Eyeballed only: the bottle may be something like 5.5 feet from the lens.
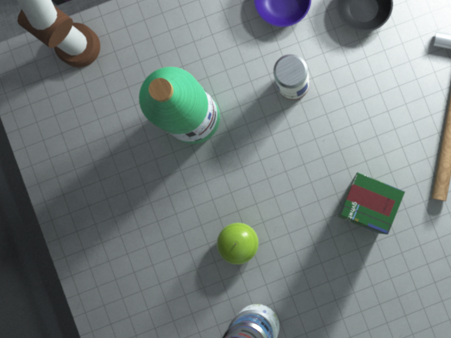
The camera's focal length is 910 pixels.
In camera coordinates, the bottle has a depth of 4.1 feet.
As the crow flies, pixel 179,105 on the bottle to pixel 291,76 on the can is 0.7 feet.
